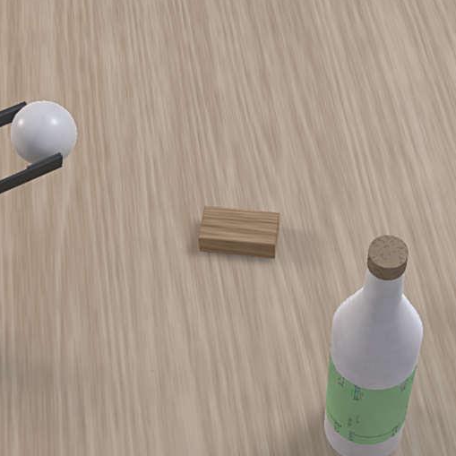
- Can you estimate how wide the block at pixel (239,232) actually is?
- 4.9 cm
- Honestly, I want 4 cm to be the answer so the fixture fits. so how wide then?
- 4.9 cm
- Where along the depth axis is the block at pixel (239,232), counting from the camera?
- 116.7 cm
